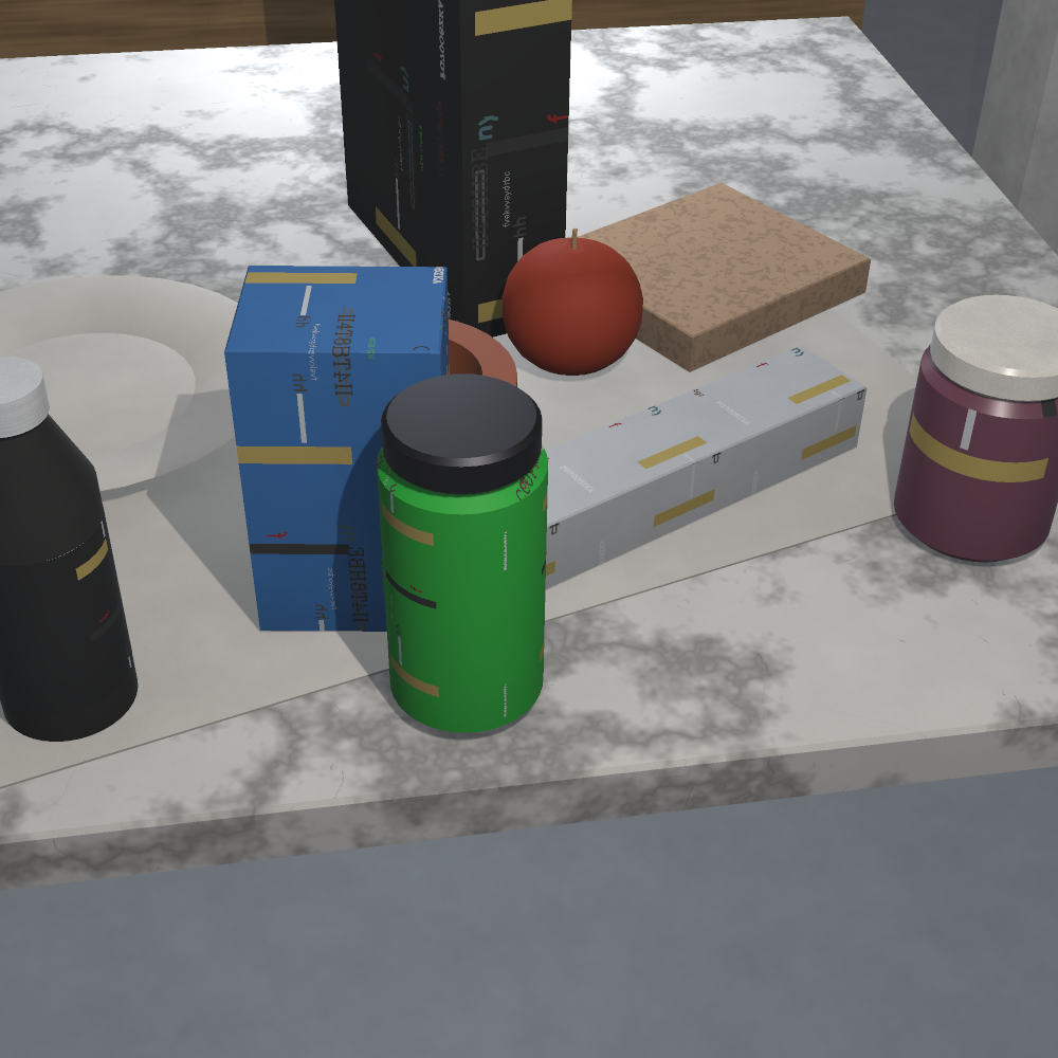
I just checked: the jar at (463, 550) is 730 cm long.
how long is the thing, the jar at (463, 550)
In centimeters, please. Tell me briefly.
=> It looks closer to 13.5 cm, so I'd double-check that 730 cm.
